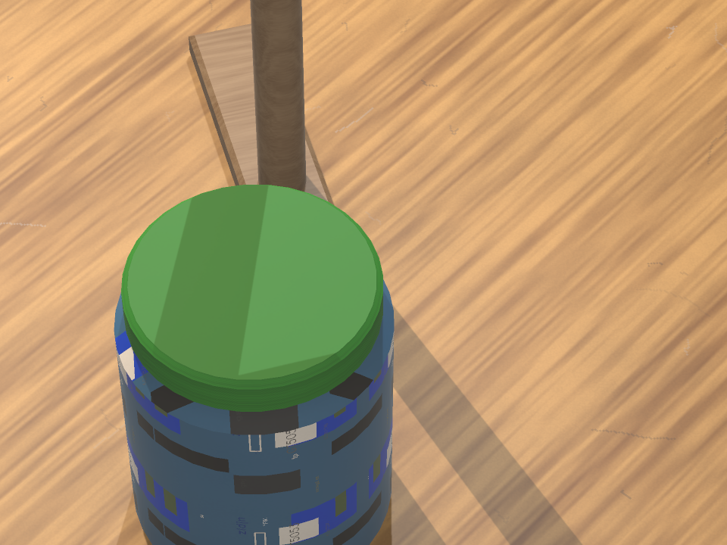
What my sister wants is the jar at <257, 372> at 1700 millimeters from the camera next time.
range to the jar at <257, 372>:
768 millimeters.
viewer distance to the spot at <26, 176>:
965 millimeters.
